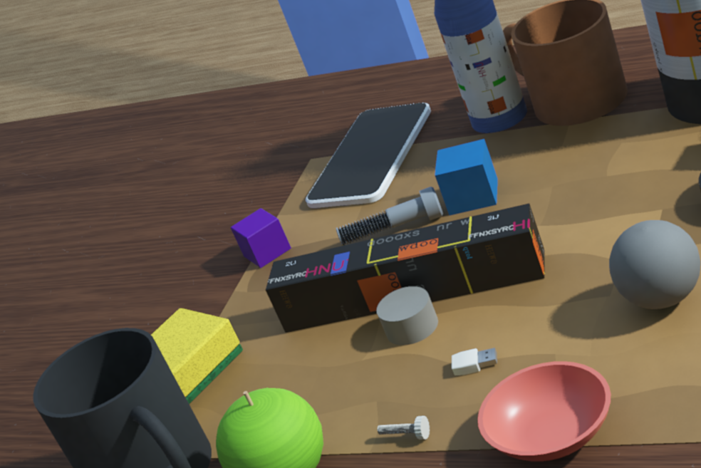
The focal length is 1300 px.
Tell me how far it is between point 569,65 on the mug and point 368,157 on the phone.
19.4 centimeters
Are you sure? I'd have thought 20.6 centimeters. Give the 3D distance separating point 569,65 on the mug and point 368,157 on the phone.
19.4 centimeters
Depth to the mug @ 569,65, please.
103.9 centimeters
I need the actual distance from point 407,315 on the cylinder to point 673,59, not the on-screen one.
29.3 centimeters
